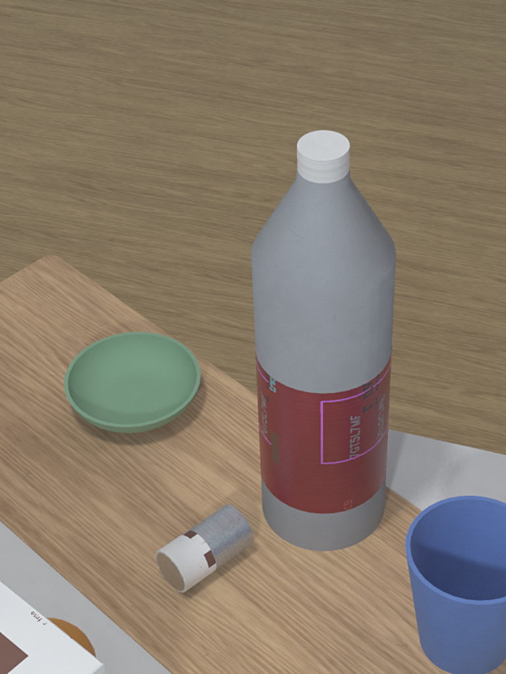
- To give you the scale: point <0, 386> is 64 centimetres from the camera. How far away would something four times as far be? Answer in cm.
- Going by the figure you gave, it's 256 centimetres.
